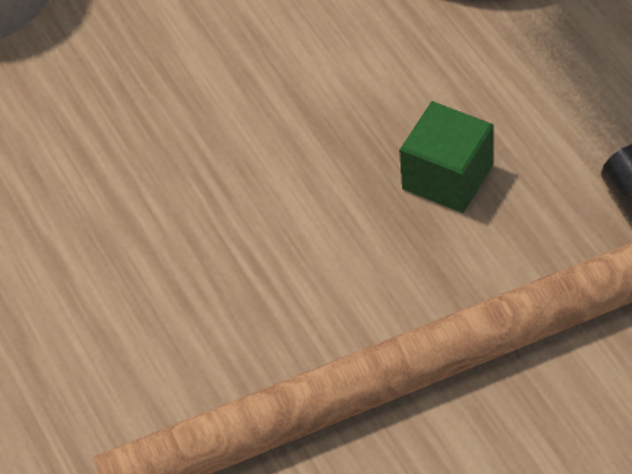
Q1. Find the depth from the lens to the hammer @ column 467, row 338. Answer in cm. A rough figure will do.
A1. approx. 69 cm

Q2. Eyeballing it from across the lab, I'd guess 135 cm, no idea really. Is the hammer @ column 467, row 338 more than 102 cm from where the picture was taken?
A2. no

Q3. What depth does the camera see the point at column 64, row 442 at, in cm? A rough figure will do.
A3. approx. 70 cm

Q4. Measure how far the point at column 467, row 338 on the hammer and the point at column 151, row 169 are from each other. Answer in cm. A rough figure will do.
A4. approx. 19 cm

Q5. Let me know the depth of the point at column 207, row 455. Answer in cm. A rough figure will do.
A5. approx. 67 cm

